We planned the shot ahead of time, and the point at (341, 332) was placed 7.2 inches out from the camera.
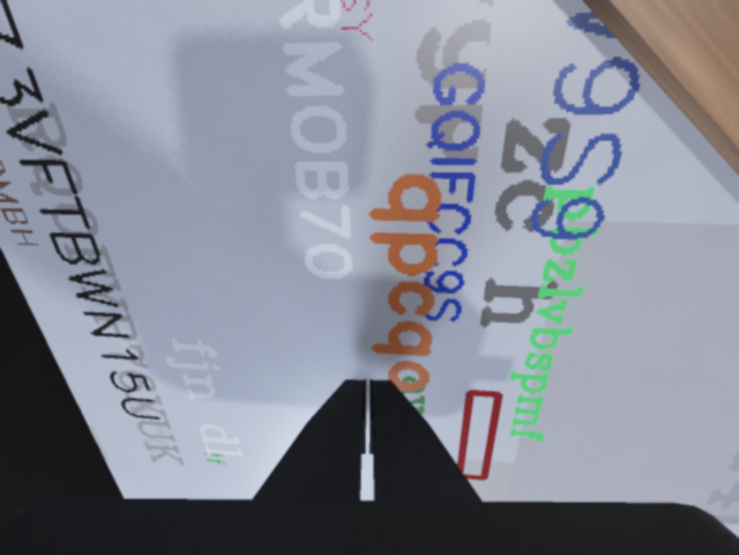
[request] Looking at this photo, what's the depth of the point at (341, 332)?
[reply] 7.2 inches
